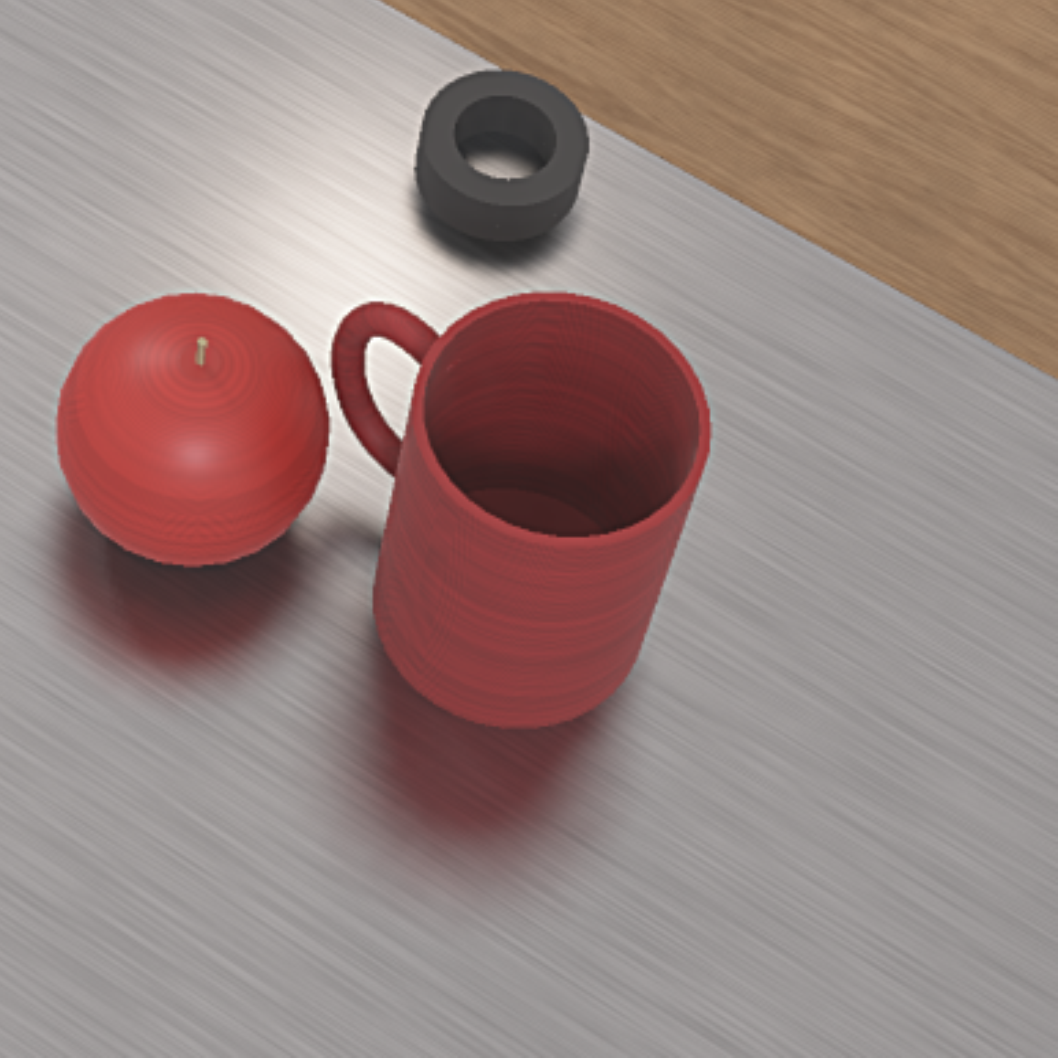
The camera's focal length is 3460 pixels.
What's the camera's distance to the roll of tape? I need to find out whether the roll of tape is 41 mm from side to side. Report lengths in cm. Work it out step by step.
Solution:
True span ~ 5.1 cm
Edges: (419, 135), (581, 175)
Apparent span = sqrt((581 - 419)**2 + (175 - 135)**2) = 167 px
Depth = focal length * true span / apparent span = 3460 * 5.1 / 167 = 105.7 cm
